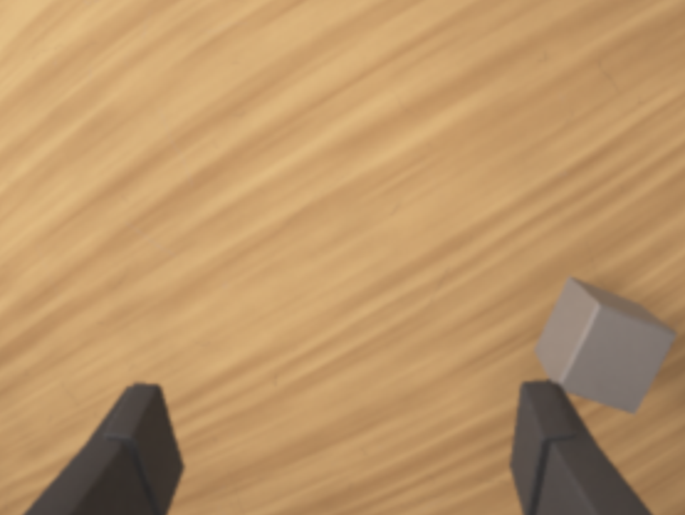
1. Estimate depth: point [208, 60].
180 millimeters
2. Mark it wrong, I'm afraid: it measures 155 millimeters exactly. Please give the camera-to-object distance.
155 millimeters
